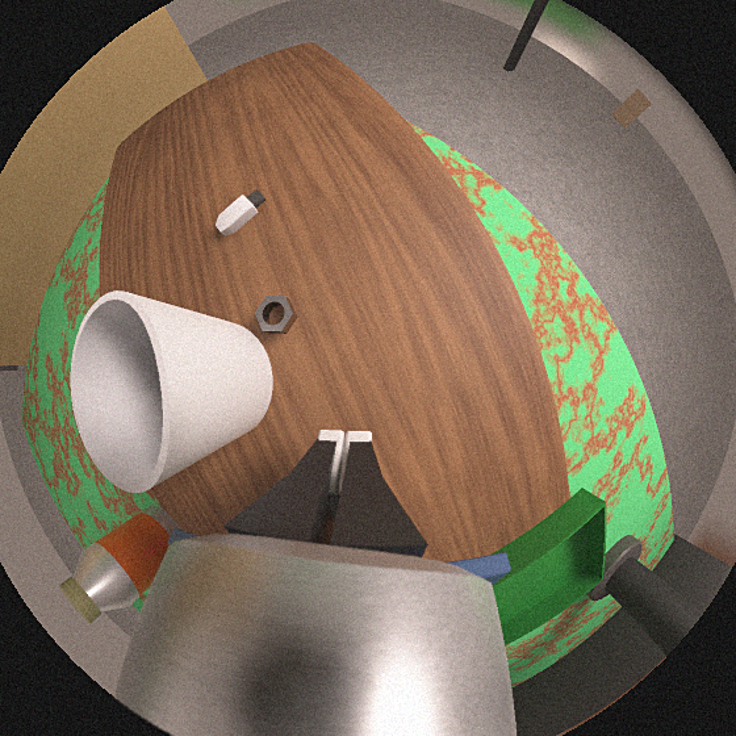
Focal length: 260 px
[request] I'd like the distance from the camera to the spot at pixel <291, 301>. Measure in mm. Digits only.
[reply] 139
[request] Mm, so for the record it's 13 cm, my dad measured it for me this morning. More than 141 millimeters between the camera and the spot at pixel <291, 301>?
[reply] No
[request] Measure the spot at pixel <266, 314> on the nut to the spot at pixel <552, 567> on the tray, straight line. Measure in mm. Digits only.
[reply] 284
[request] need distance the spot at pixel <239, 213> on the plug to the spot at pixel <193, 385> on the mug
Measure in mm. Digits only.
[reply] 113
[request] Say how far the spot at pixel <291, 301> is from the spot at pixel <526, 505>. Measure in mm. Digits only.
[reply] 192
